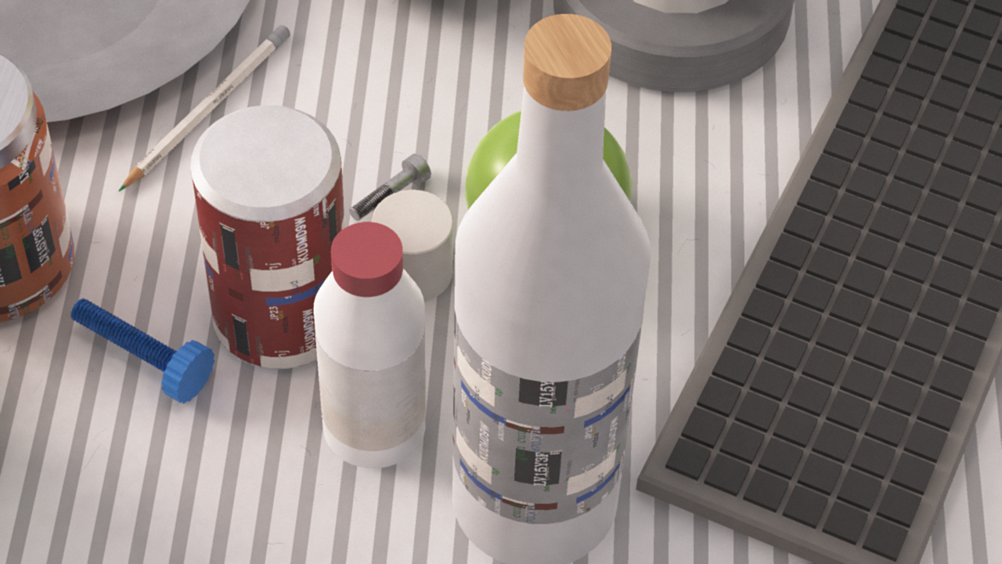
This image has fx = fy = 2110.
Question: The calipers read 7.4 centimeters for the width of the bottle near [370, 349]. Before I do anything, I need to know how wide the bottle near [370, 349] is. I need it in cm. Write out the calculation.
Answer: Physical size ≈ 7.4 cm, as given
So the width is 7.4 cm.
